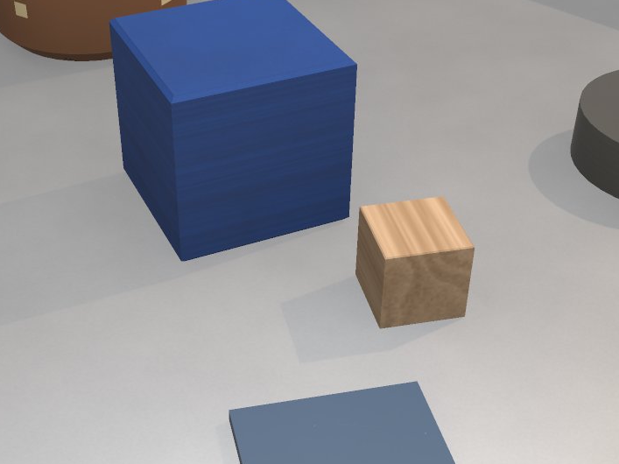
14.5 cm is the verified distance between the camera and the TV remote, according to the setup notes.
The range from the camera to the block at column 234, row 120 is 29.2 cm.
